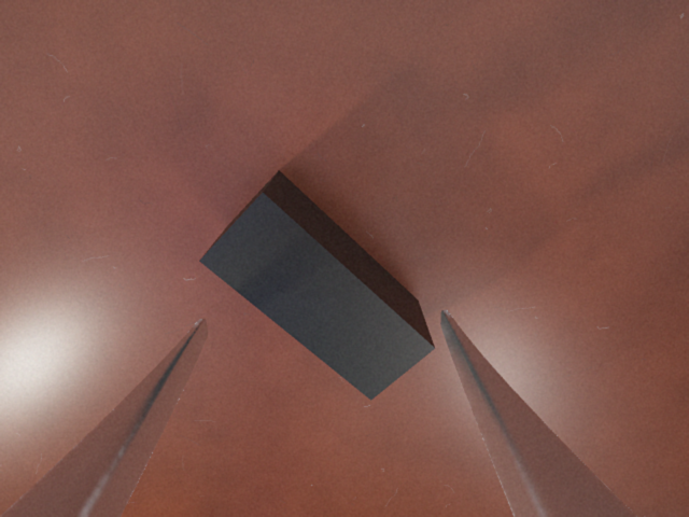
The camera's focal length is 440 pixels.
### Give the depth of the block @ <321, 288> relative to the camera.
approximately 16.3 centimeters

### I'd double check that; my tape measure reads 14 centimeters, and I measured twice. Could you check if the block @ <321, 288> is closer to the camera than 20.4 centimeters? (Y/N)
Y

